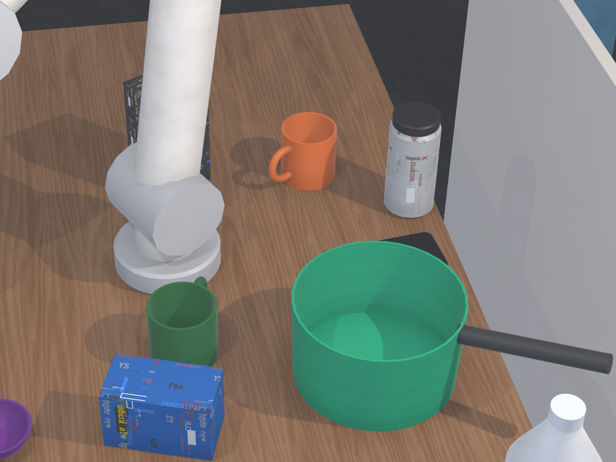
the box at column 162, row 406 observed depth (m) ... 1.45
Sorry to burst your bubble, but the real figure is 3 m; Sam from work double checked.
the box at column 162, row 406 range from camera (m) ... 3
